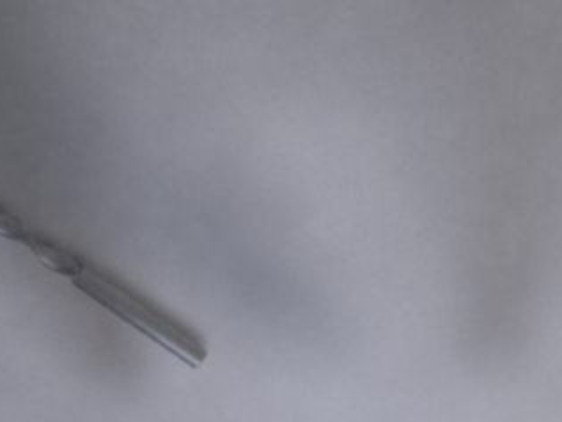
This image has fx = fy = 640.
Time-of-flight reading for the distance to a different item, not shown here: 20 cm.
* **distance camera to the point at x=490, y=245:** 12 cm
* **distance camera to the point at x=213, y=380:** 13 cm
